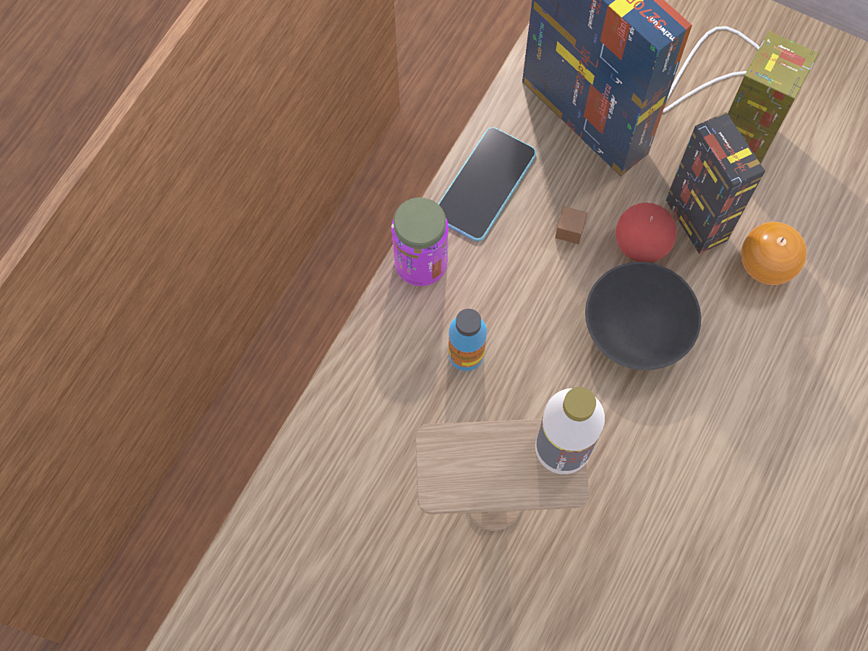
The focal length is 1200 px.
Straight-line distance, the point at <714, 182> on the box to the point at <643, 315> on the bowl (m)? 0.2 m
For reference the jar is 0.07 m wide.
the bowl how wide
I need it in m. 0.15 m
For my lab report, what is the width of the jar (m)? 0.07 m
